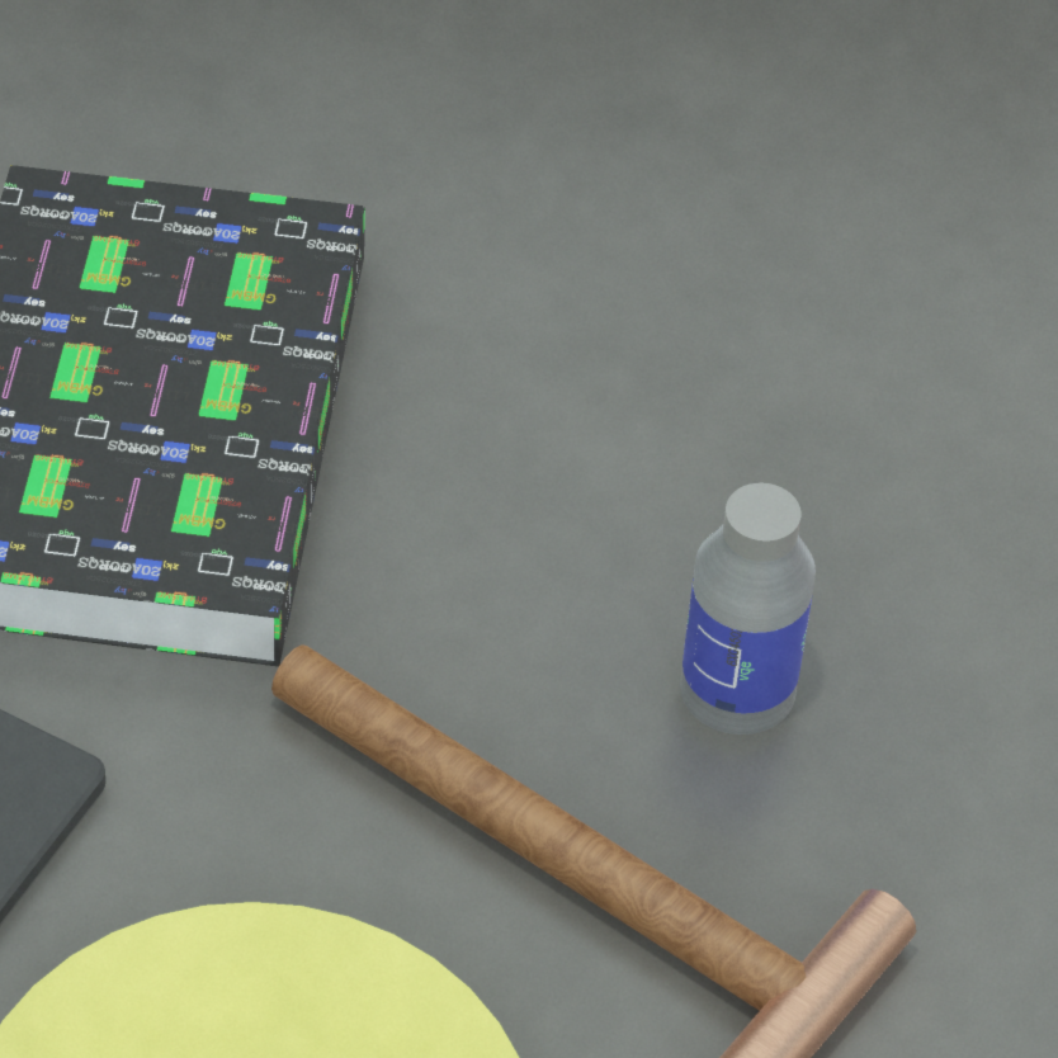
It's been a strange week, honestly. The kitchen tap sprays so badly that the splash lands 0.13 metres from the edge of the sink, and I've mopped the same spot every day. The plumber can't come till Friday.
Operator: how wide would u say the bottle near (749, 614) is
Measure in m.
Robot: 0.05 metres
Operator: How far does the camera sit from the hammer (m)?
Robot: 1.55 metres
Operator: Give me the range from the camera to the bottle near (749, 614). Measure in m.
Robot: 1.56 metres
